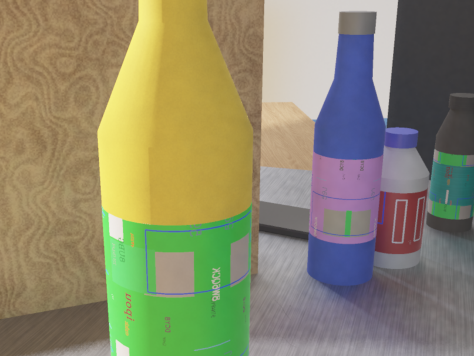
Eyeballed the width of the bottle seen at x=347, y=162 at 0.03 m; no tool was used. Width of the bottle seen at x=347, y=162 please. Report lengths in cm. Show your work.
Depth ≈ 55.5 cm
Edge pixels: (313, 145), (383, 149)
Size in pixels = √((383 - 313)² + (149 - 145)²) = 70 px
Focal length ≈ 650 px
Physical size = depth × size in pixels / focal length = 55.5 × 70 / 650 = 6.0 cm
